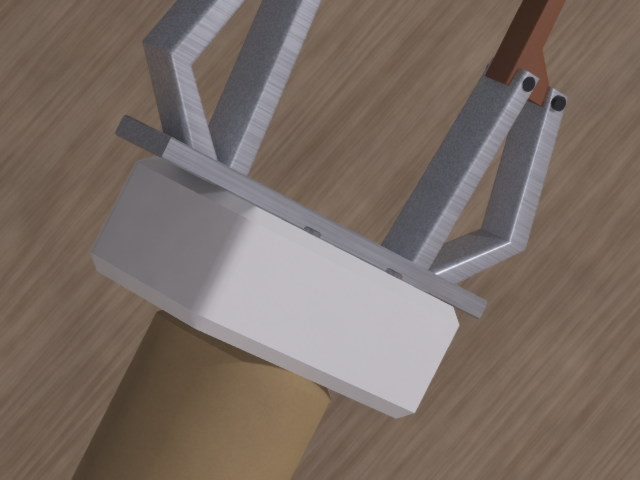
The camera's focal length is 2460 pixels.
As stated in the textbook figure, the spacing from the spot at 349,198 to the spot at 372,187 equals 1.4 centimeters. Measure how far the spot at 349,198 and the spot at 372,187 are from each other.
1.4 centimeters
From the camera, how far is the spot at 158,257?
around 53.8 centimeters
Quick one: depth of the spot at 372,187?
around 134.7 centimeters
